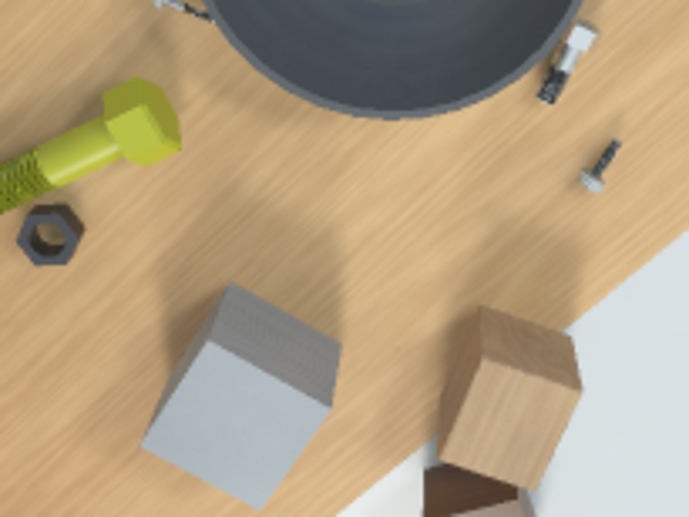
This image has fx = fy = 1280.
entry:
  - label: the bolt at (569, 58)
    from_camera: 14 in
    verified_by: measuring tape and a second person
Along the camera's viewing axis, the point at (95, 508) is 17 in out.
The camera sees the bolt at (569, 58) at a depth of 14 in.
